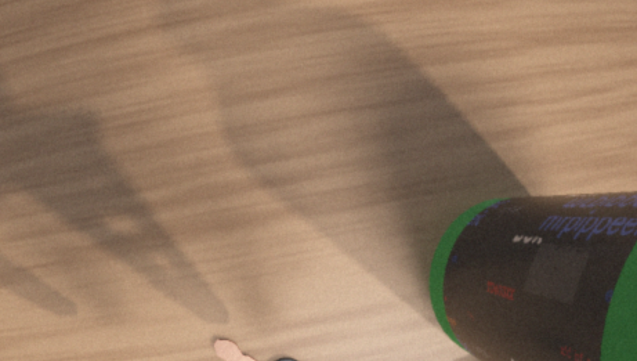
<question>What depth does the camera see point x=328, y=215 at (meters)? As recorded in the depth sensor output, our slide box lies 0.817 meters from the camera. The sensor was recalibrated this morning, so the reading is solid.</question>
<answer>0.189 m</answer>
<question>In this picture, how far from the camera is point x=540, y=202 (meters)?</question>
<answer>0.148 m</answer>
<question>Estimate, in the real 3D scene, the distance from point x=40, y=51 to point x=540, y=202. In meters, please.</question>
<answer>0.176 m</answer>
